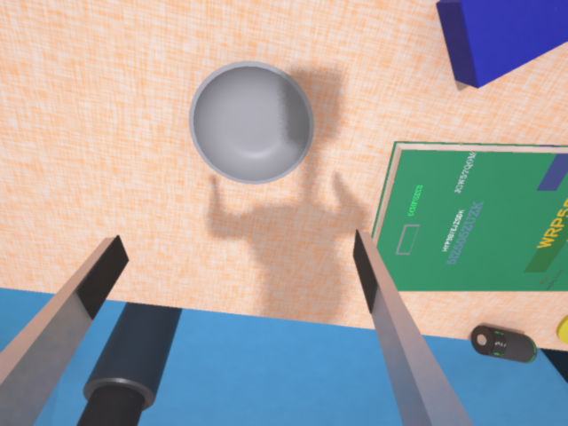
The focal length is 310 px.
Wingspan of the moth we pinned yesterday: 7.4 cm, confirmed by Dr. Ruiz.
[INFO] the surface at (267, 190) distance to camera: 25.7 cm.
